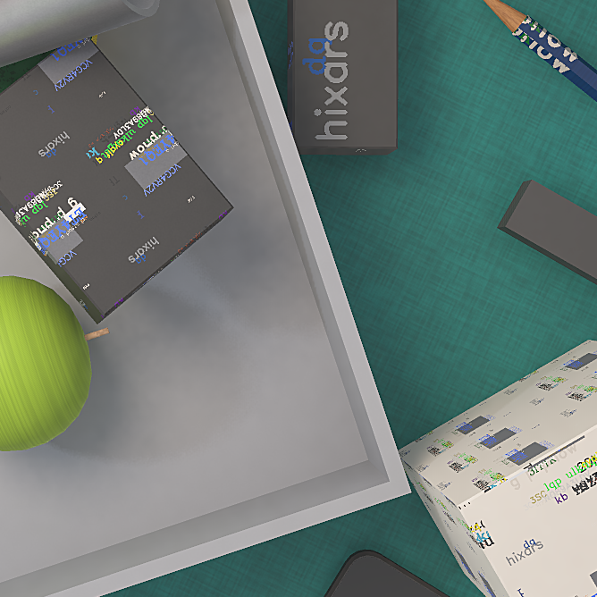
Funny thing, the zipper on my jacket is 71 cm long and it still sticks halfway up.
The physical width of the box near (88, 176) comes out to 9.2 cm.
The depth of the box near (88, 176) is 62.6 cm.
